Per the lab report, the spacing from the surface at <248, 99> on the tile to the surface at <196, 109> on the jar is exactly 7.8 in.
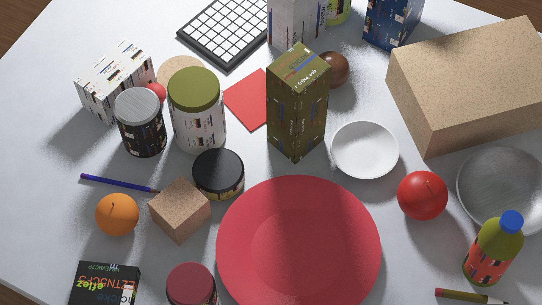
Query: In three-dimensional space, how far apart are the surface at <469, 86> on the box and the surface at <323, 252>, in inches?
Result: 15
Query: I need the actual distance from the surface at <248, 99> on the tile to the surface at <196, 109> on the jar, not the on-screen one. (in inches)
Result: 7.8
